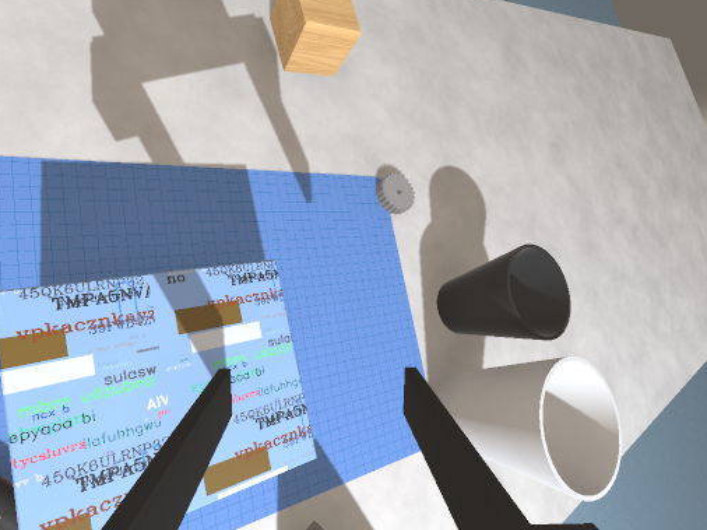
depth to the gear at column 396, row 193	34.8 cm
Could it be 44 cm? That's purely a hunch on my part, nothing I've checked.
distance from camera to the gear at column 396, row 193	34.8 cm
